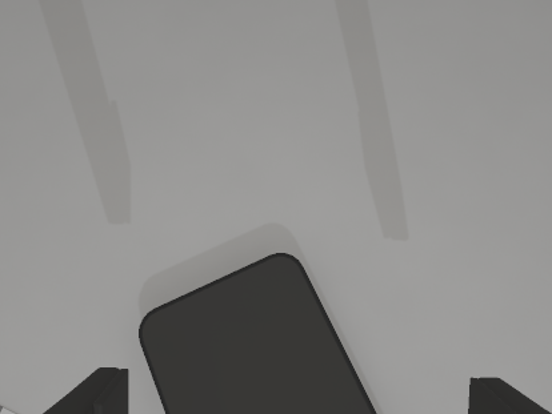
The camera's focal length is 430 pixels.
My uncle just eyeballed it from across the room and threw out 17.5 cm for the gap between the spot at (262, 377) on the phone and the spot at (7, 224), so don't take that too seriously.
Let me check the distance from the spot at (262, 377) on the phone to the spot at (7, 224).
12.6 cm
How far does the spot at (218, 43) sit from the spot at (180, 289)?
12 cm
